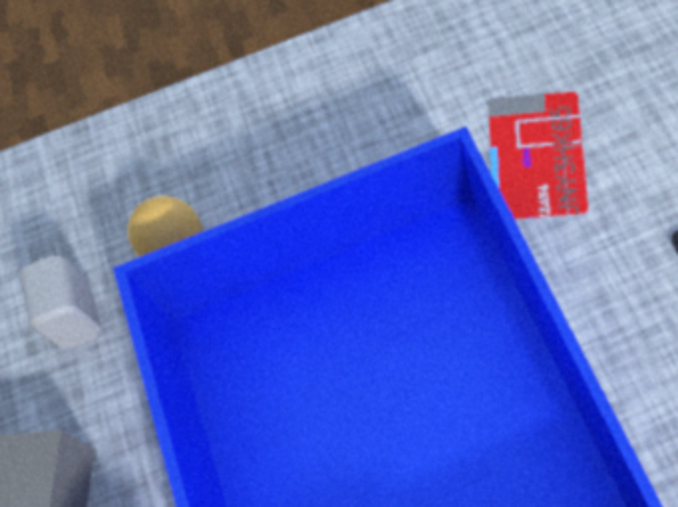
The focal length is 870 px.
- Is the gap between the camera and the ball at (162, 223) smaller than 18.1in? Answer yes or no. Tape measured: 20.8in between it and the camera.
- no
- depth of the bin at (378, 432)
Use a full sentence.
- Relative to the camera, the bin at (378, 432) sits at a depth of 18.5in.
